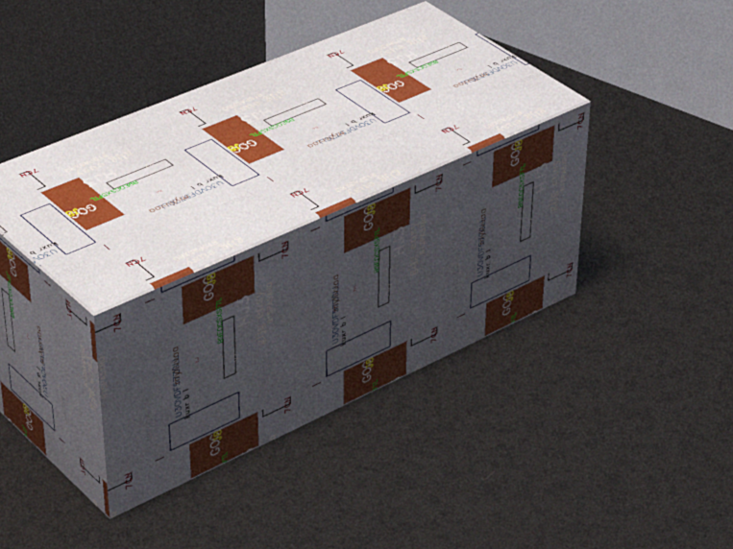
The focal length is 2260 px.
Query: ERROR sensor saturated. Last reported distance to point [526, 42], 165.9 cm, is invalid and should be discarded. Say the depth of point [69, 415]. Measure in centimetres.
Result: 82.1 cm
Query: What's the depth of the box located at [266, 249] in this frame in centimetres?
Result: 81.1 cm
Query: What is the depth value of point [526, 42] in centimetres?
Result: 264.4 cm
